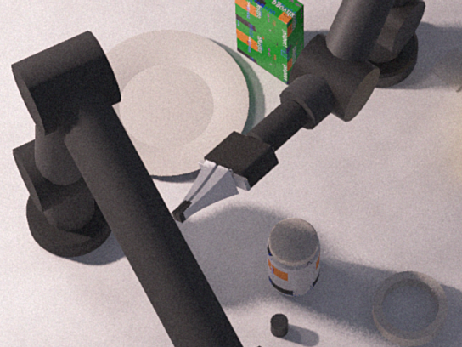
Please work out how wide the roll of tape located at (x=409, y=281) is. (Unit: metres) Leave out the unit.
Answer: 0.1
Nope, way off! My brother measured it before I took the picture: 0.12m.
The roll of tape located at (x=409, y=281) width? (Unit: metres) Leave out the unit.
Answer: 0.12
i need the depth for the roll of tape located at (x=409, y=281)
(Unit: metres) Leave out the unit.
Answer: 4
